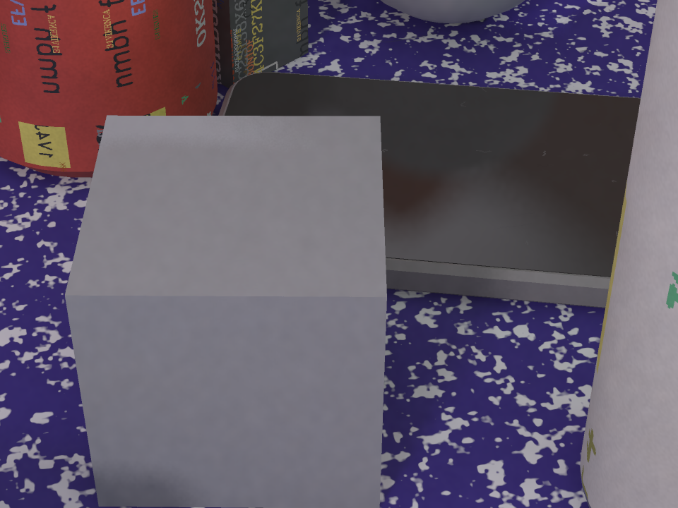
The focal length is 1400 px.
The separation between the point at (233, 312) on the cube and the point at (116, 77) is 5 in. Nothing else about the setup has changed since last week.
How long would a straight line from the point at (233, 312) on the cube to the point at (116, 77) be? Straight line: 5 in.
